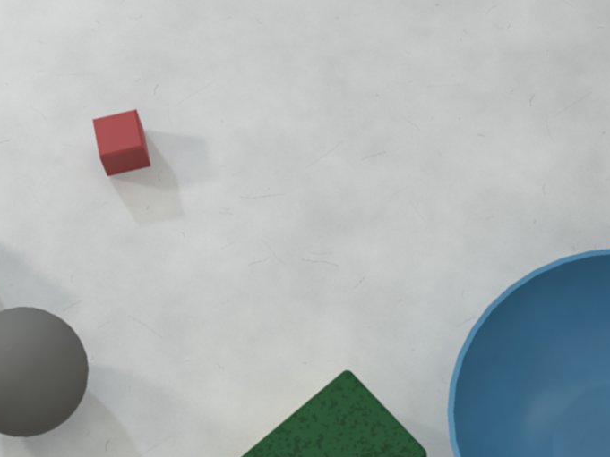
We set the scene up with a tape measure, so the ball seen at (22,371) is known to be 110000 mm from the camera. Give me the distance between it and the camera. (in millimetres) That 110000 mm doesn't fit this picture. I'd estimate 1007 mm.
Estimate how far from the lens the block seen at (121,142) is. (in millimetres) ~1102 mm
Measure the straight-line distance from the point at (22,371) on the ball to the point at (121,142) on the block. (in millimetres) ~157 mm
